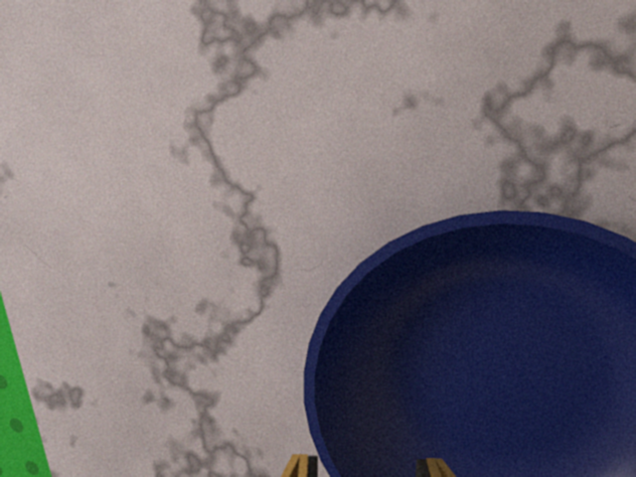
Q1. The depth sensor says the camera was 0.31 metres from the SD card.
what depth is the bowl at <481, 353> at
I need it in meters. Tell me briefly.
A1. Estimated at 0.15 metres.

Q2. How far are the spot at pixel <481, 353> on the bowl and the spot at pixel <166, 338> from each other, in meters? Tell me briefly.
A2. Around 0.1 metres, point to point.

